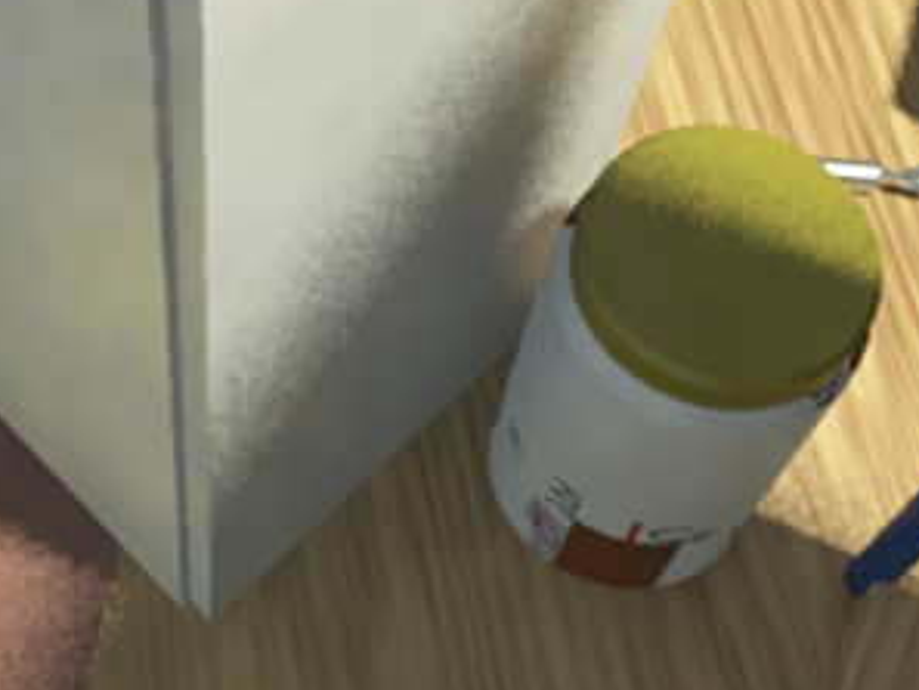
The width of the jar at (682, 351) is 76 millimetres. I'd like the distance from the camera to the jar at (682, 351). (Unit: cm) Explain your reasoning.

Actual size ≈ 7.6 cm (as stated)
Opposite edges: (548, 259), (798, 447)
Size in the image = √((798 − 548)² + (447 − 259)²) = 313 px
Focal length ≈ 1800 px
Depth = focal length × actual size / size in the image = 1800 × 7.6 / 313 = 43.7 cm
